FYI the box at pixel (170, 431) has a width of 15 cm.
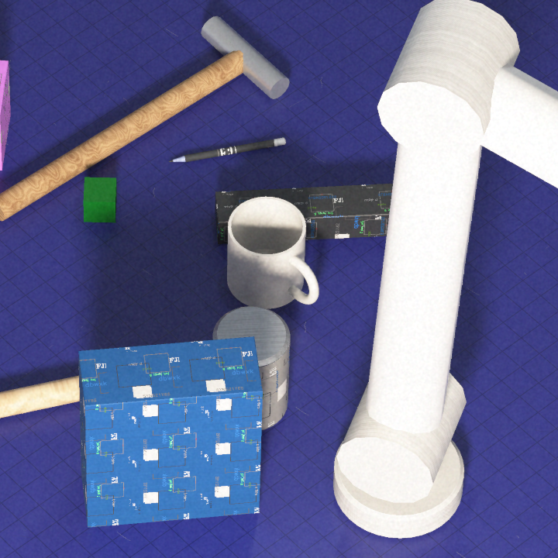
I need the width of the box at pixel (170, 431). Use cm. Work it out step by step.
Real size: about 15.0 cm, as given
Answer: 15.0 cm
